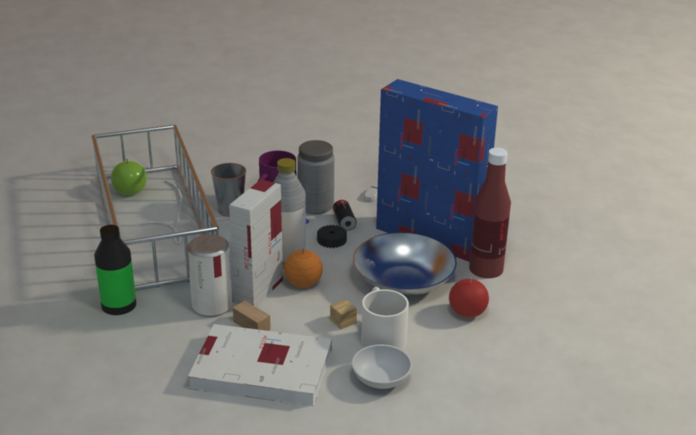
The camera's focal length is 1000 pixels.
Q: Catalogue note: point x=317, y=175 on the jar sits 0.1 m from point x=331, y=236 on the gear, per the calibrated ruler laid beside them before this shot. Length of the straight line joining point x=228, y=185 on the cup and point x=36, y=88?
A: 0.63 m
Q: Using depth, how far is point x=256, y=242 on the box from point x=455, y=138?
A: 0.3 m
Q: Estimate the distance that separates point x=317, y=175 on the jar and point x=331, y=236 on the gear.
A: 0.1 m
